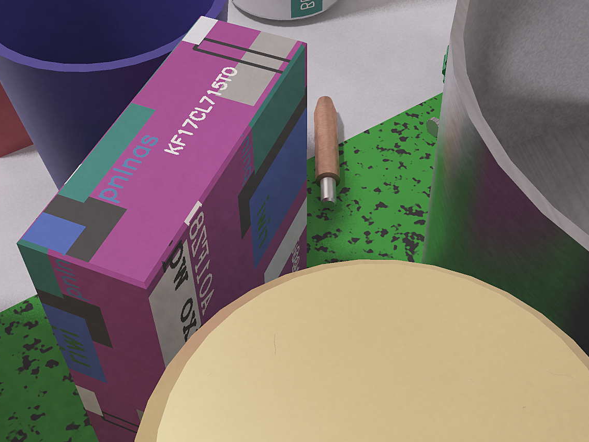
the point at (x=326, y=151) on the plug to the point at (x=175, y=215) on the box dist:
13.9 cm
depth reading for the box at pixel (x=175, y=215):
16.6 cm
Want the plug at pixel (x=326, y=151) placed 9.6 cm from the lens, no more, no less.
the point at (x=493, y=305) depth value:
13.3 cm
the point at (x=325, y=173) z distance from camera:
29.2 cm
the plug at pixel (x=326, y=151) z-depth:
29.9 cm
